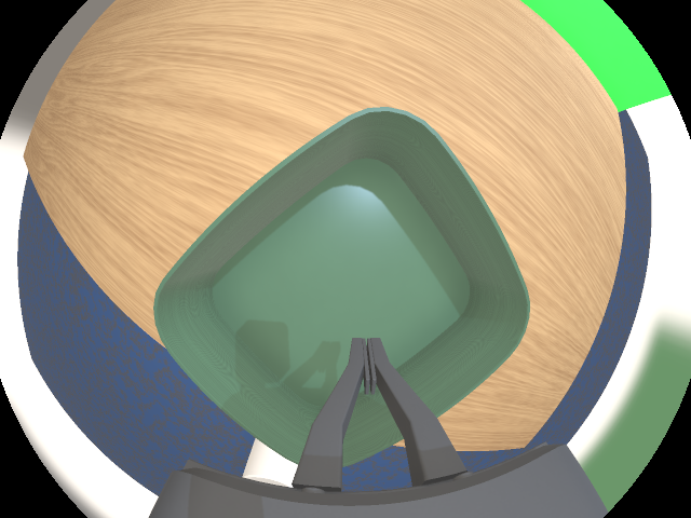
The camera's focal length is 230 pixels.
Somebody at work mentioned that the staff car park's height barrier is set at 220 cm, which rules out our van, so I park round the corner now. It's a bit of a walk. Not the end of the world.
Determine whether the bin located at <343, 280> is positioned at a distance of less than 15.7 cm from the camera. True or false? False
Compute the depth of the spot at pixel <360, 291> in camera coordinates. 19.9 cm
